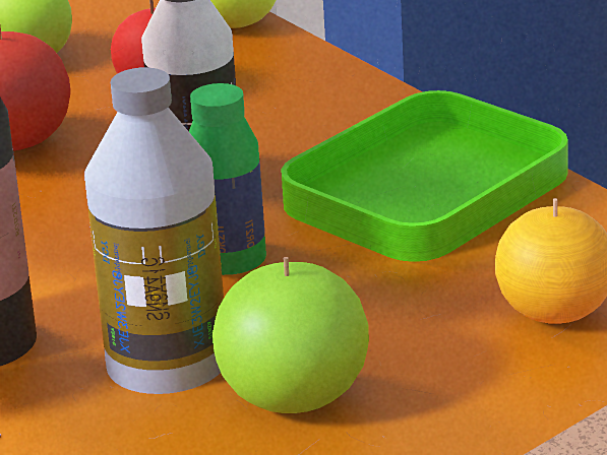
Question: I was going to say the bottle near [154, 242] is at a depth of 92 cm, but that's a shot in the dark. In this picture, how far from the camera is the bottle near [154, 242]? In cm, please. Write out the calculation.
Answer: True span ≈ 17.6 cm
Edge pixels: (137, 68), (172, 392)
Apparent span = √((172 - 137)² + (392 - 68)²) = 326 px
Focal length ≈ 2220 px
Depth = focal length × true span / apparent span = 2220 × 17.6 / 326 = 119.9 cm
